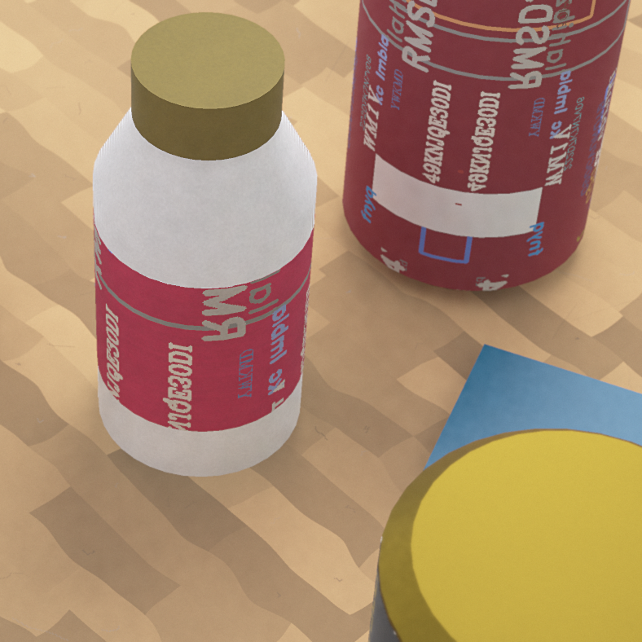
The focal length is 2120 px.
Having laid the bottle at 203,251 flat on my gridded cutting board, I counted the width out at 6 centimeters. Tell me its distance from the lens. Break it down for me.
Actual size ~ 6.0 cm, as given
Endpoints: (94, 244), (312, 244)
Apparent size = 312 - 94 = 218 px
Depth = focal length * actual size / apparent size = 2120 * 6.0 / 218 = 58.3 cm
